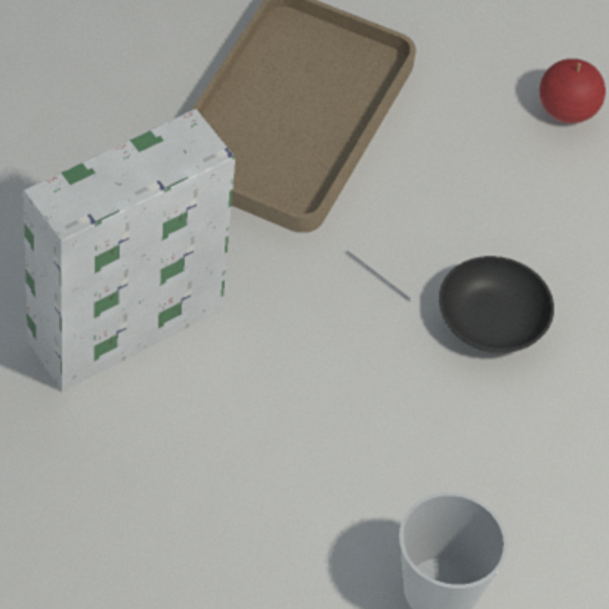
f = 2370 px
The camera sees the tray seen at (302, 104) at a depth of 2.2 metres.
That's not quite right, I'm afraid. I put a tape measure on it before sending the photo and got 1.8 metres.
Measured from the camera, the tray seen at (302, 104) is 1.8 metres away.
